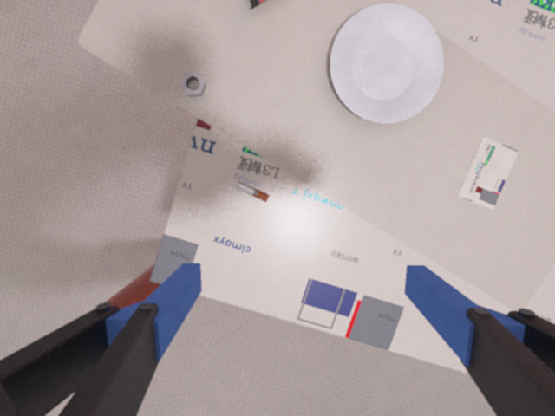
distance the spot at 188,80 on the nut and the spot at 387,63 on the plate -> around 253 mm
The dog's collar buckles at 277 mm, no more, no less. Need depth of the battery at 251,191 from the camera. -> around 396 mm
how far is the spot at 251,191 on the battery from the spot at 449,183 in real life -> around 267 mm
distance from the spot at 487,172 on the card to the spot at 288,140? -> around 275 mm
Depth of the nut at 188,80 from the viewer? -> around 381 mm
